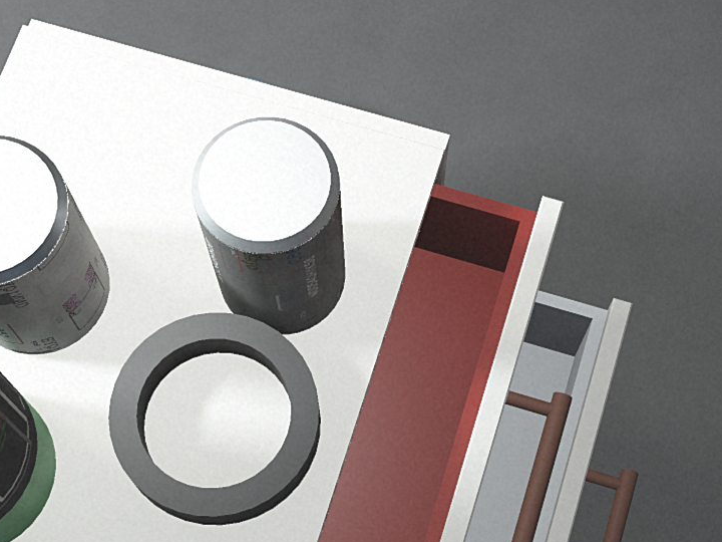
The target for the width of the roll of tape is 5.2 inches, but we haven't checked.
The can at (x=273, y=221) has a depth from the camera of 23.3 inches.
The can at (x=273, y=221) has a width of 2.5 inches.
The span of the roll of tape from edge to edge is 4 inches.
